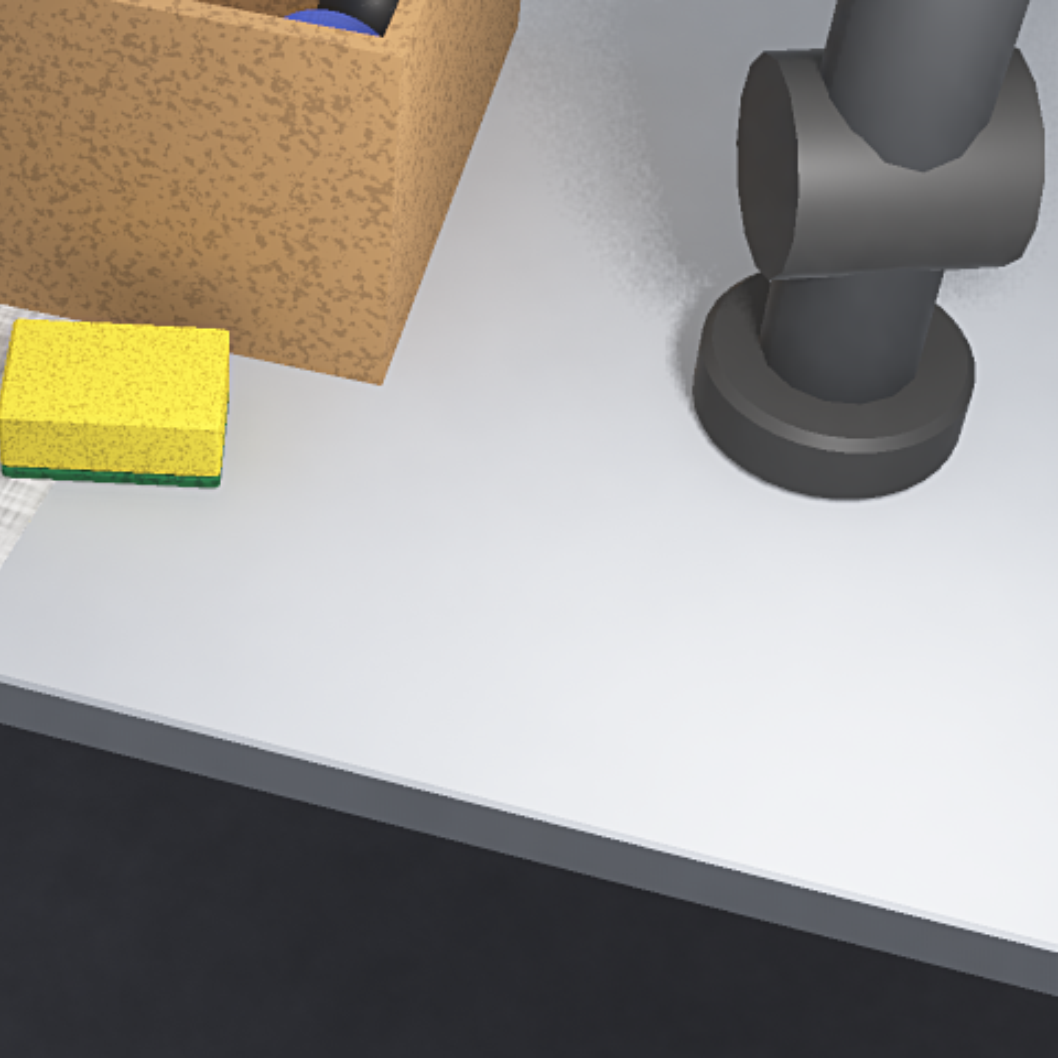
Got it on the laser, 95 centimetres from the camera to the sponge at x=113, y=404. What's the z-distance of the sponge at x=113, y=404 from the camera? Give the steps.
Distance = 95.0 cm (from the question)
Answer: 95.0 cm
